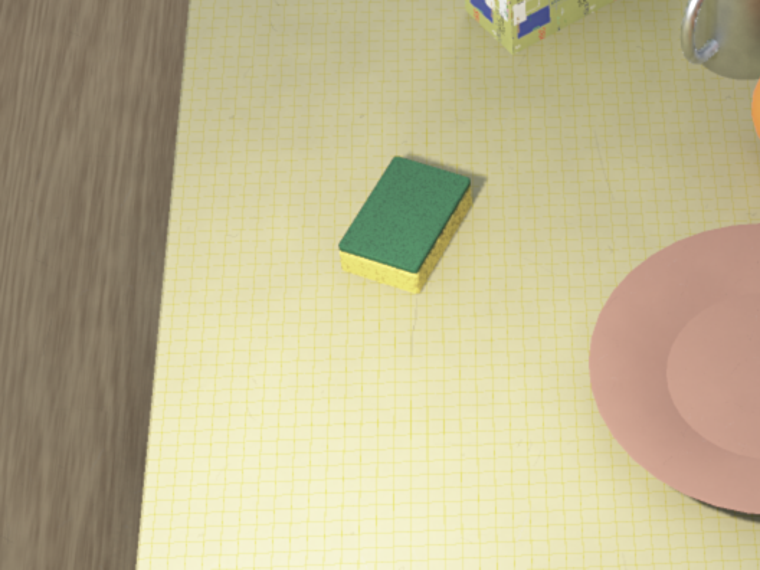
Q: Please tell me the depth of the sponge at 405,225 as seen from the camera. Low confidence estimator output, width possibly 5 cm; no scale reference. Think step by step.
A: Physical size ≈ 6.4 cm
Endpoints: (366, 200), (445, 247)
Apparent size = √((445 - 366)² + (247 - 200)²) = 92 px
Focal length ≈ 2350 px
Distance from the camera = focal length × physical size / apparent size = 2350 × 6.4 / 92 = 163.5 cm
